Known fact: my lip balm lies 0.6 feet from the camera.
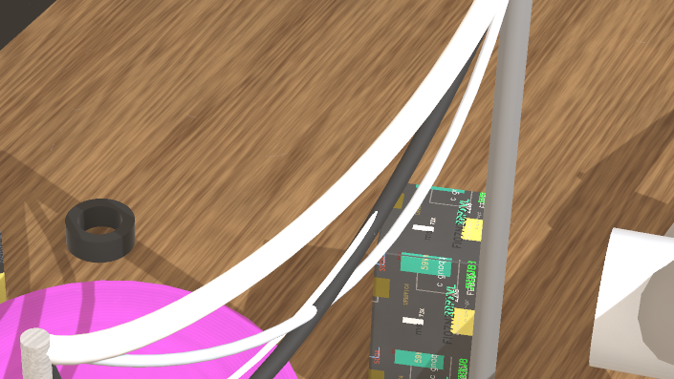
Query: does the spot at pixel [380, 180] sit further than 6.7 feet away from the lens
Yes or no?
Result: No
